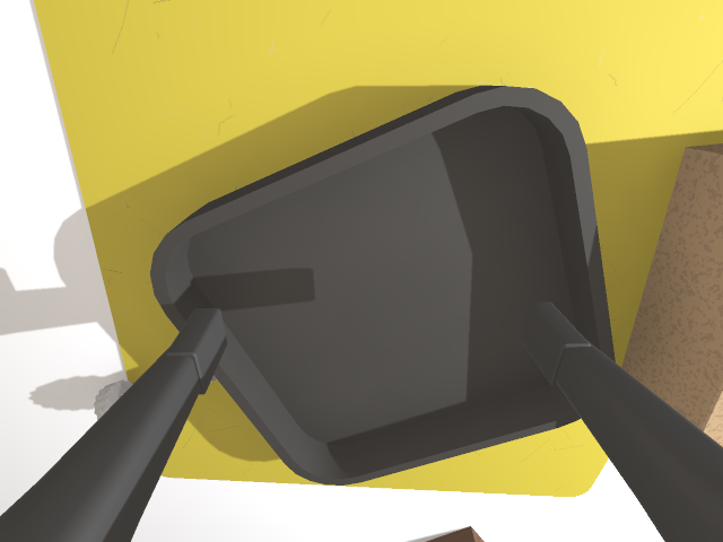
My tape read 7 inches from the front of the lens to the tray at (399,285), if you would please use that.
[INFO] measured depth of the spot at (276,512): 11 inches.
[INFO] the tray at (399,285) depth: 7 inches.
